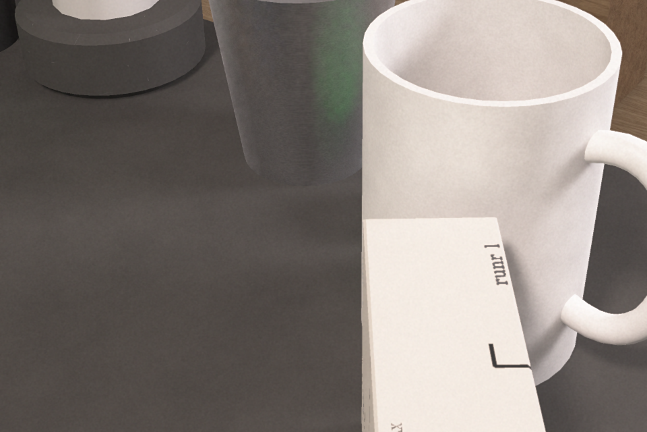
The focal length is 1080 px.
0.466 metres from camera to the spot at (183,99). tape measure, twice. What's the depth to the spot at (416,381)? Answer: 0.221 metres
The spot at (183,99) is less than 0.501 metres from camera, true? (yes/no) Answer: yes
